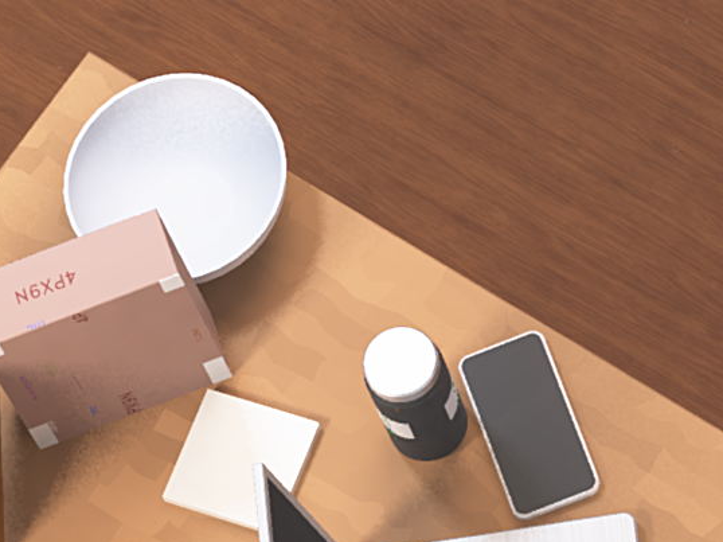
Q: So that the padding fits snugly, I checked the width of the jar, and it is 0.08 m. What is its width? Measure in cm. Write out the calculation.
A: True size = 8.0 cm (given)
So the width is 8.0 cm.
